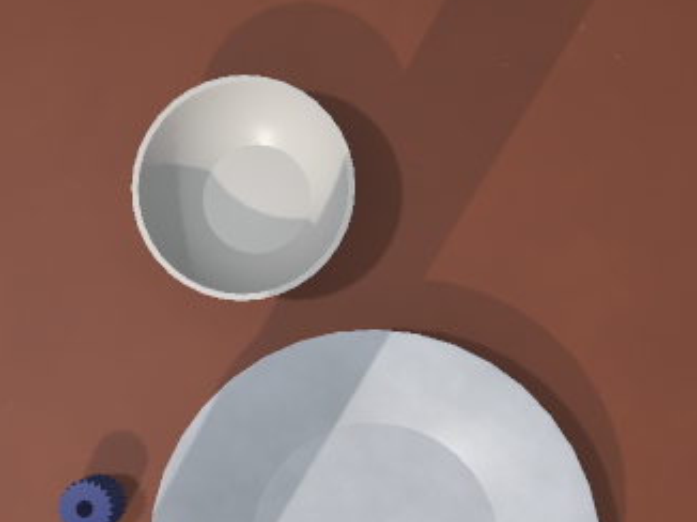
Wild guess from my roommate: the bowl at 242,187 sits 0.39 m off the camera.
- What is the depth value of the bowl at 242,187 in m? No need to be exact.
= 0.38
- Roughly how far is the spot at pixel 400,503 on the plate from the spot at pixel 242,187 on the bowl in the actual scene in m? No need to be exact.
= 0.18
